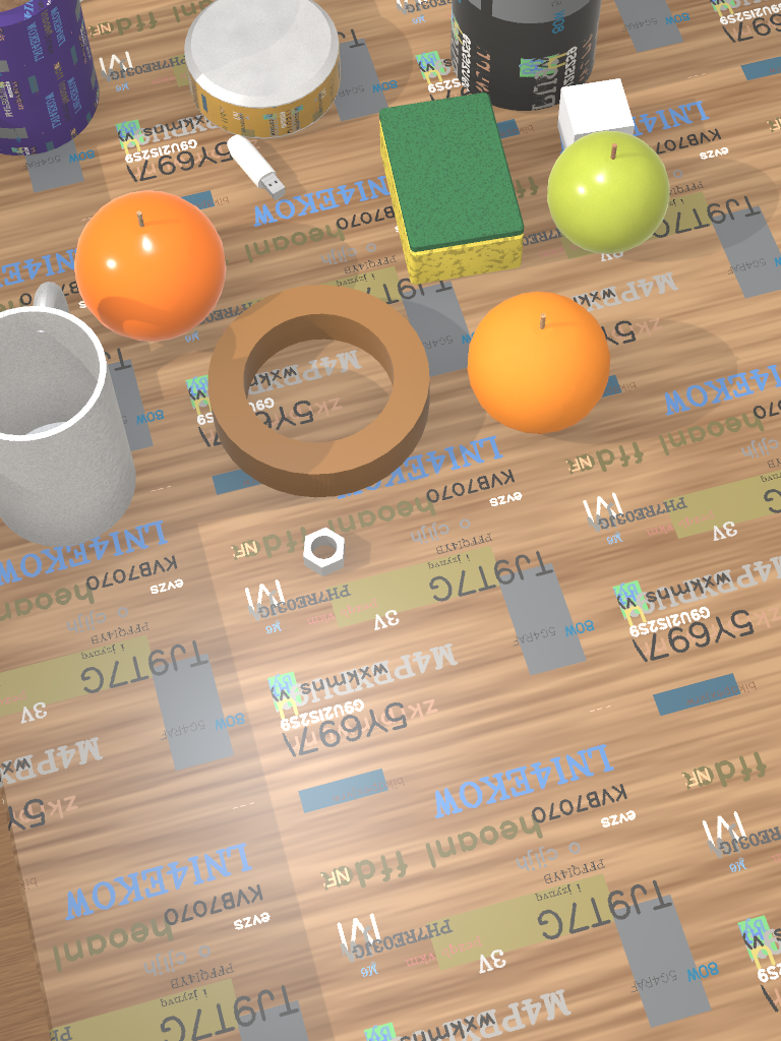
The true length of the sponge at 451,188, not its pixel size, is 9.8 centimetres.
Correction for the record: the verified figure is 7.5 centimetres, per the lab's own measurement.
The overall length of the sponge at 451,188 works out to 7.5 centimetres.
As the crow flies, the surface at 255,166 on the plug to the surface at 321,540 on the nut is 17.5 centimetres.
